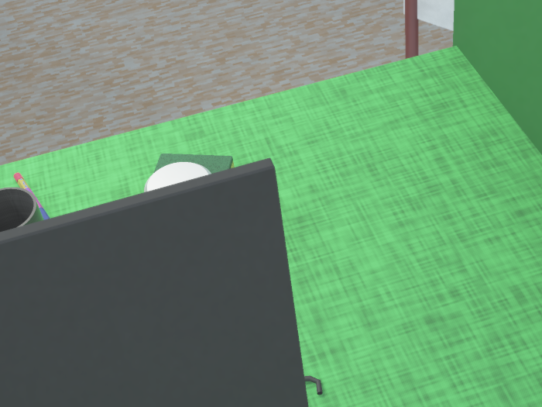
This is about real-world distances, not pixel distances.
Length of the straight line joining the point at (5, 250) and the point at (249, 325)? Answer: Approx. 14.8 cm
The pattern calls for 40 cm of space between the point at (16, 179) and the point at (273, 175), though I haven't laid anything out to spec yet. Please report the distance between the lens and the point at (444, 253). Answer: Approx. 102.5 cm
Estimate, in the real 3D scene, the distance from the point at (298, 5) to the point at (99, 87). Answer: Approx. 71.4 cm
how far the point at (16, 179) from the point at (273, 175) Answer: Approx. 79.1 cm
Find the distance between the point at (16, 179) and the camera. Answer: Approx. 117.8 cm
